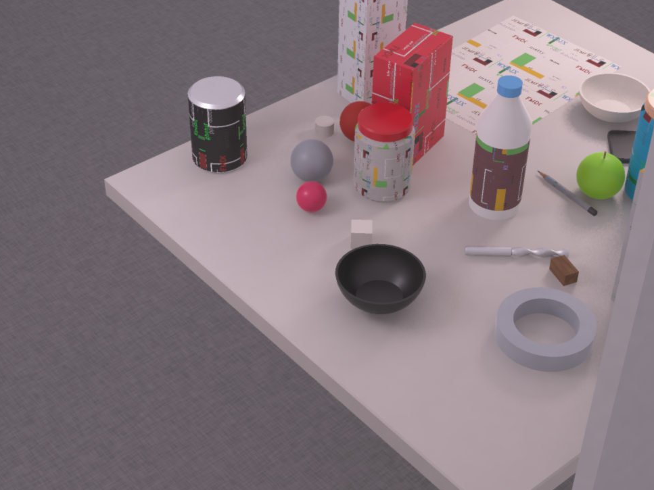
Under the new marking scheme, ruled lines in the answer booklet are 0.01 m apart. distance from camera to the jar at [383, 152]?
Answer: 1.55 m
